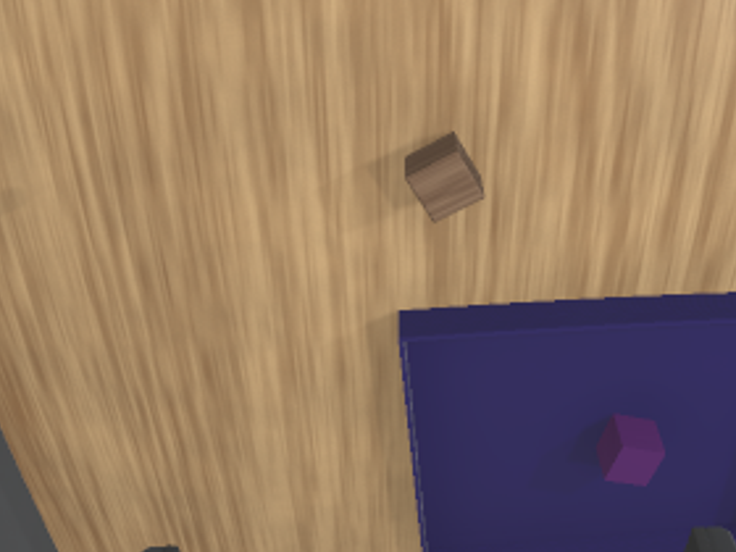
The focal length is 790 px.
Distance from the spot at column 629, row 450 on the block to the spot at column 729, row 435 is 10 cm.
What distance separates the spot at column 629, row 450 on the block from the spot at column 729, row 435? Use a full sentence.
As the crow flies, the spot at column 629, row 450 on the block to the spot at column 729, row 435 is 10 cm.

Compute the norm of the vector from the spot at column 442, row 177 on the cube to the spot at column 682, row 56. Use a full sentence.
The distance from the spot at column 442, row 177 on the cube to the spot at column 682, row 56 is 15 cm.

